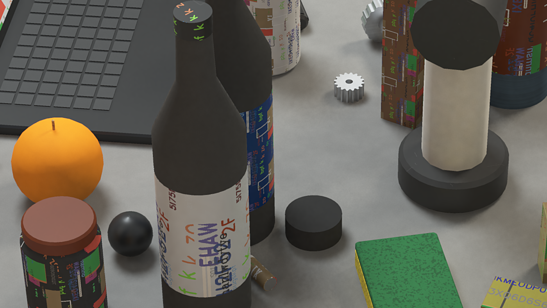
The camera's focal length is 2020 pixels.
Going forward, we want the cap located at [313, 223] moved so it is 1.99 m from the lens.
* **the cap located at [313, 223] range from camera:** 1.77 m
